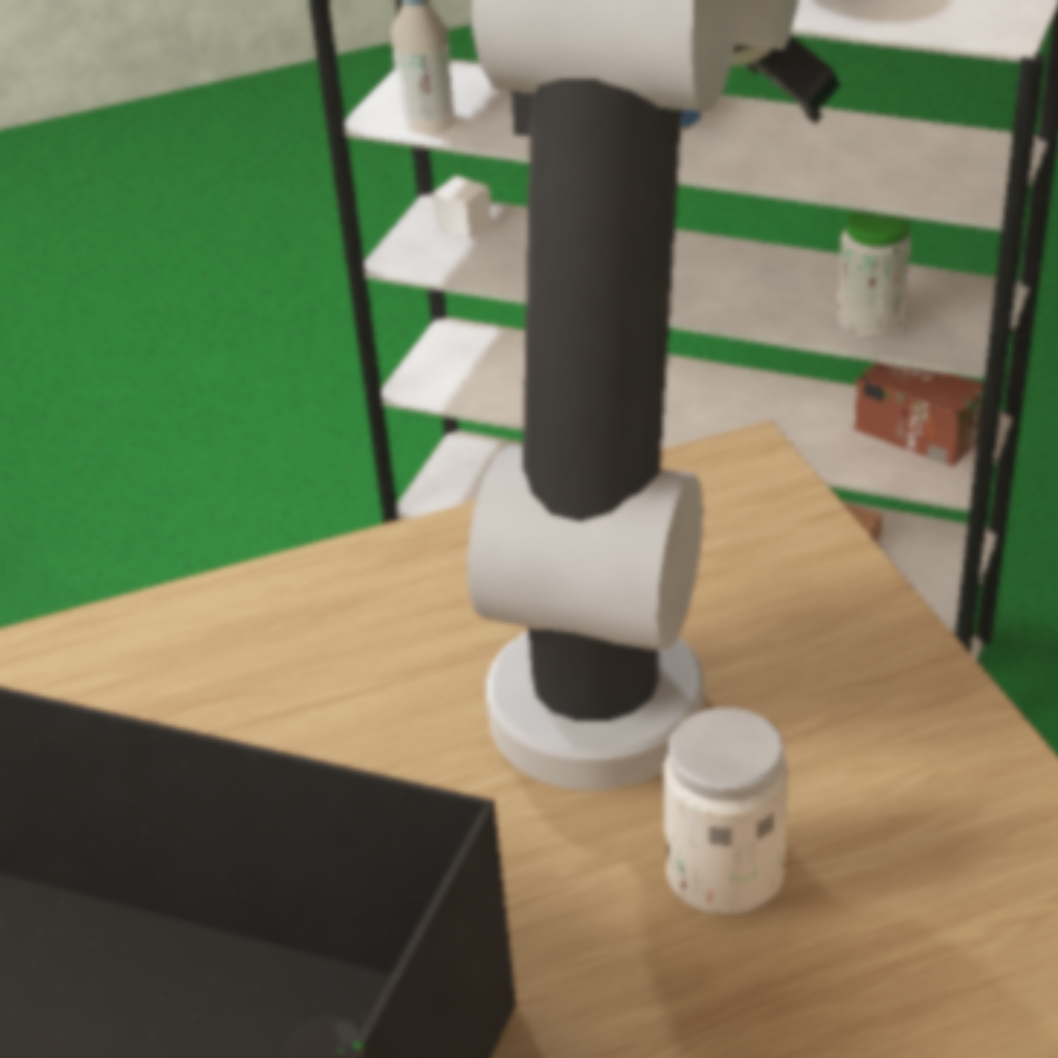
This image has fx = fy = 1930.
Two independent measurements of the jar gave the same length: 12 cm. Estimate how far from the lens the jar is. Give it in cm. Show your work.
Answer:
Real span ~ 12.0 cm, as given
Edges: (726, 708), (726, 911)
Span in pixels = 911 - 708 = 203 px
Depth = focal length * real span / span in pixels = 1930 * 12.0 / 203 = 114.1 cm
